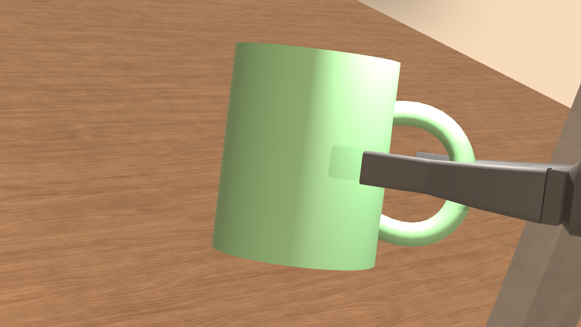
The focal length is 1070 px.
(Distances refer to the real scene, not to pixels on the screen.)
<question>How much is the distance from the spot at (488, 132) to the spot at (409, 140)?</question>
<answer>50 centimetres.</answer>
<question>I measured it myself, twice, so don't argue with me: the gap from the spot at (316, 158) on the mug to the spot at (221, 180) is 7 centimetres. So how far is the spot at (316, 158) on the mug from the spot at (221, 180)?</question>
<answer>7 centimetres.</answer>
